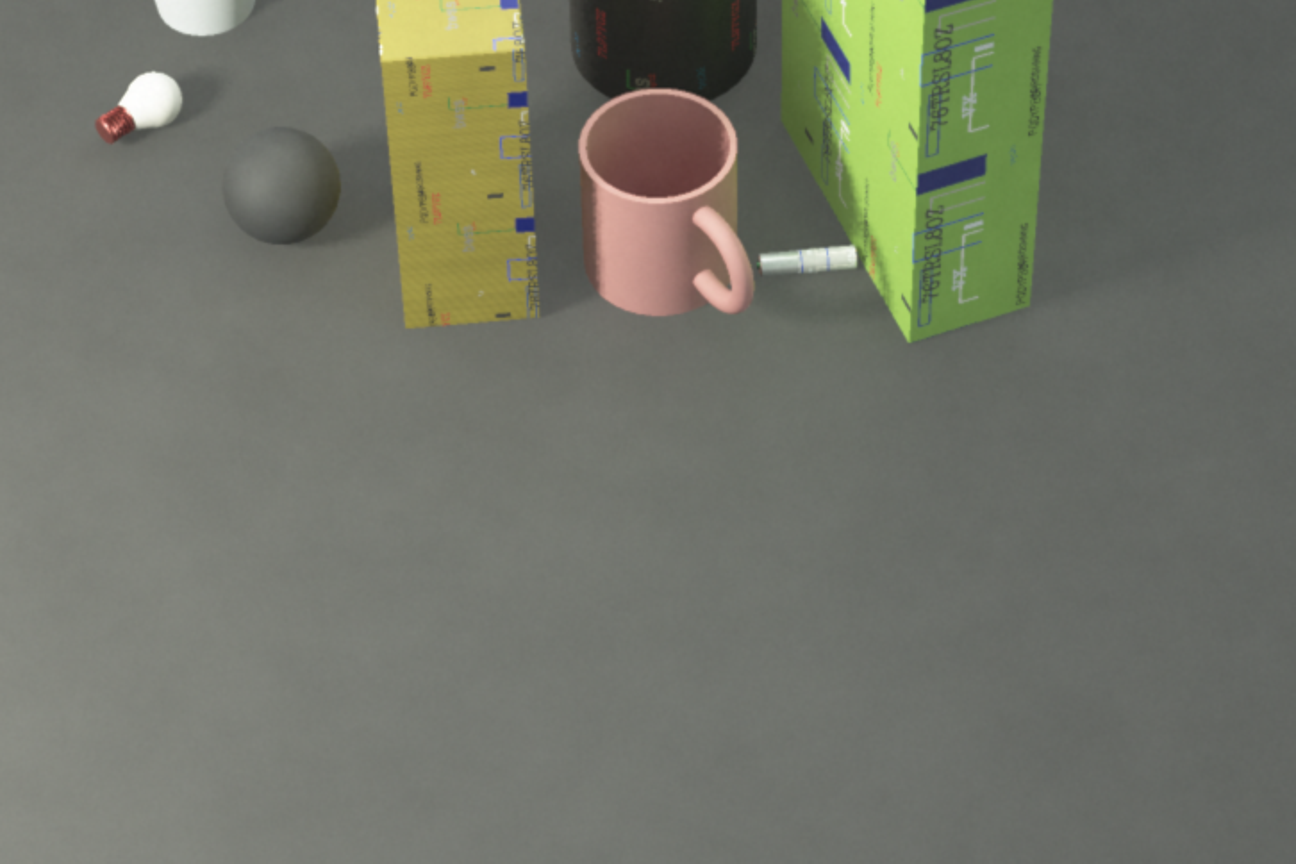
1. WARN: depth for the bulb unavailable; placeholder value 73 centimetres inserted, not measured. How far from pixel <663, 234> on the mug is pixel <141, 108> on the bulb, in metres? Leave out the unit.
0.27
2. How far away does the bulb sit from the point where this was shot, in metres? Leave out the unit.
1.94
